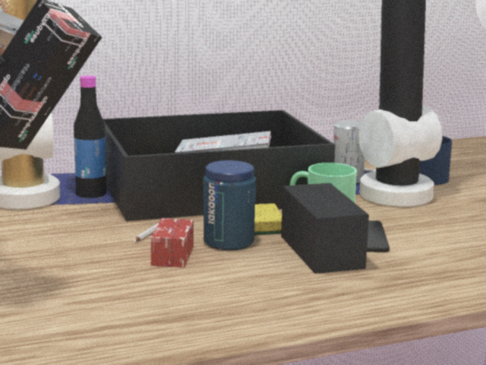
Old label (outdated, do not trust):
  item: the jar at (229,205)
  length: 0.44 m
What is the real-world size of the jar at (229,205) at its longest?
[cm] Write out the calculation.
Depth ≈ 162.8 cm
Opposite edges: (229, 160), (229, 250)
Size in the image = 250 - 160 = 90 px
Focal length ≈ 970 px
Physical size = depth * size in the image / focal length = 162.8 * 90 / 970 = 15.1 cm
